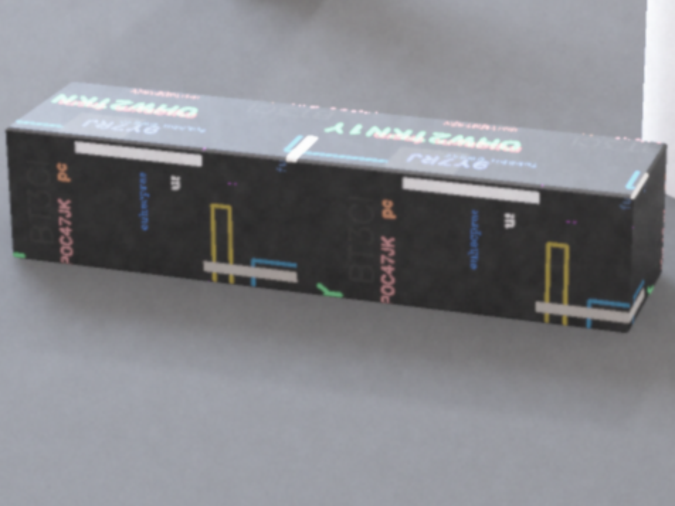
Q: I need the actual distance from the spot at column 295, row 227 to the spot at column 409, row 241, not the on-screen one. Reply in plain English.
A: The Euclidean distance from the spot at column 295, row 227 to the spot at column 409, row 241 measures 3.3cm.
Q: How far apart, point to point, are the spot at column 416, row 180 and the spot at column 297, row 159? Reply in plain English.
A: As the crow flies, the spot at column 416, row 180 to the spot at column 297, row 159 is 3.5cm.
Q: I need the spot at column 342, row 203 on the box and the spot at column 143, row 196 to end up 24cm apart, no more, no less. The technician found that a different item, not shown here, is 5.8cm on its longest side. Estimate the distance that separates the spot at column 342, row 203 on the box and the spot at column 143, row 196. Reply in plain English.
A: As the crow flies, the spot at column 342, row 203 on the box to the spot at column 143, row 196 is 6cm.
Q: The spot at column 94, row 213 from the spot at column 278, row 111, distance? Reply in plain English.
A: A string stretched from the spot at column 94, row 213 to the spot at column 278, row 111 would measure 6.2cm.
